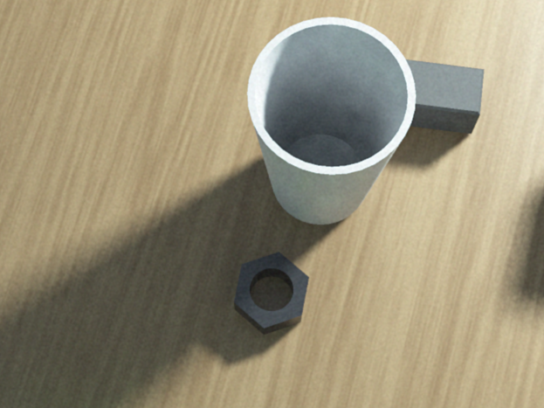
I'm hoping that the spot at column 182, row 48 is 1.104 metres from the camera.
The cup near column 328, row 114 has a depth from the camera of 0.611 metres.
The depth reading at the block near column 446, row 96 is 0.612 metres.
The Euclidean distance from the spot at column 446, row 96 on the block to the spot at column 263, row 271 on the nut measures 0.121 metres.
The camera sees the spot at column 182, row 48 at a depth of 0.65 metres.
